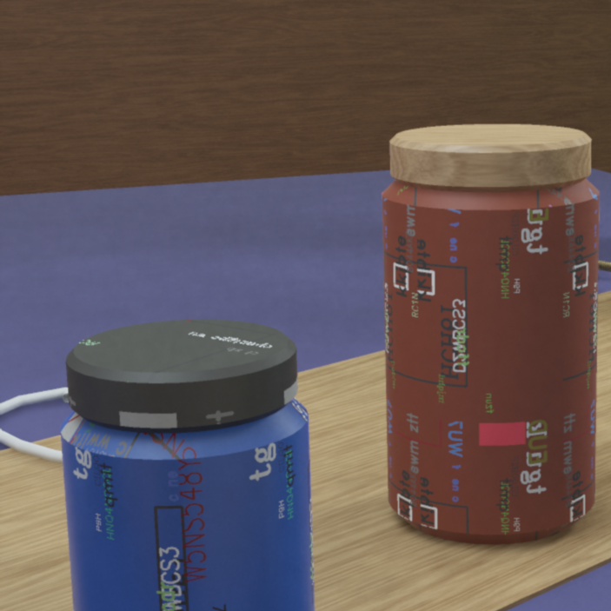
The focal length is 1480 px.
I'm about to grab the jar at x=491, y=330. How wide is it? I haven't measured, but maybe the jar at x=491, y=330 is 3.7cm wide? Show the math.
Depth ≈ 50.8 cm
Opposite edges: (385, 334), (596, 334)
Size in the image = 596 − 385 = 211 px
Physical size = depth × size in the image / focal length = 50.8 × 211 / 1480 = 7.2 cm
